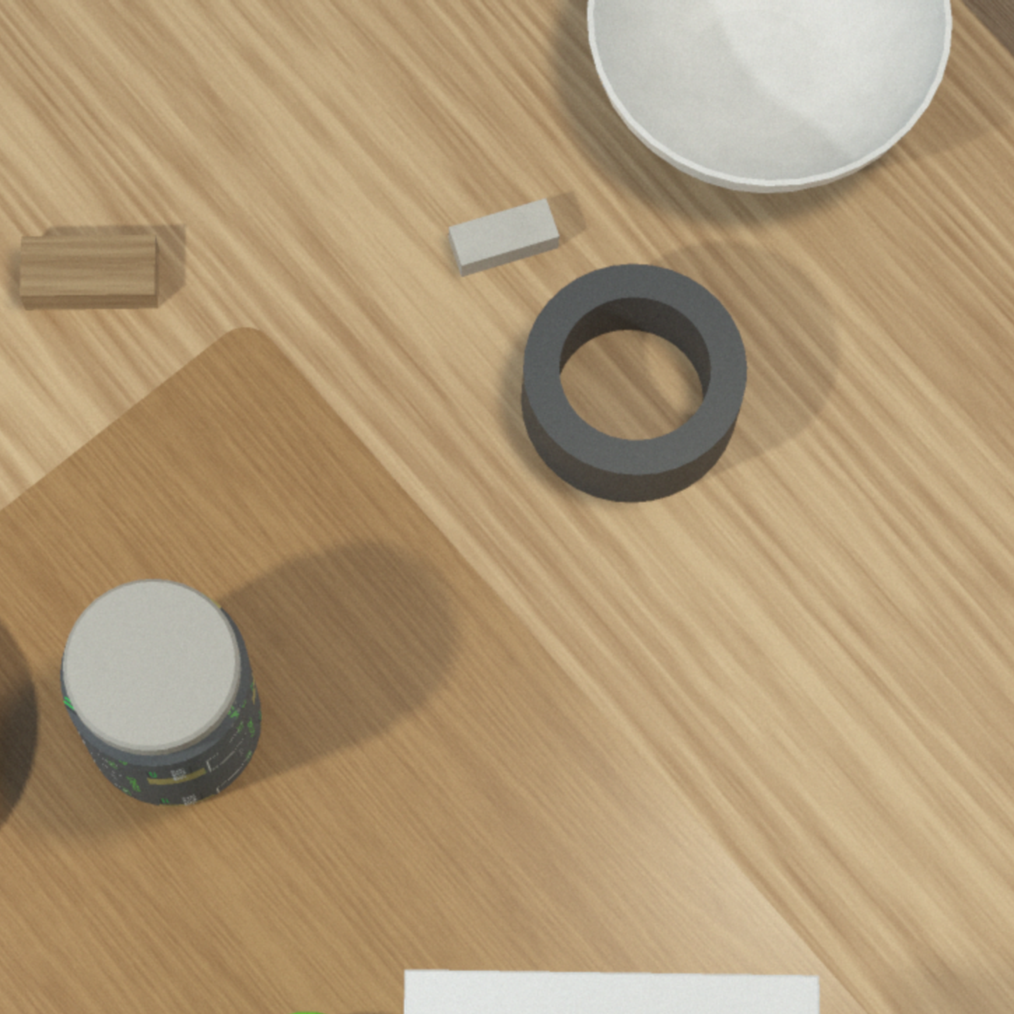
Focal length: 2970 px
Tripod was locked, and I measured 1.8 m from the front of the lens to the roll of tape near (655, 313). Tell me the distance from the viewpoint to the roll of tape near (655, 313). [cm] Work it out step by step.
Depth = 180.0 cm, as given
So the depth is 180.0 cm.
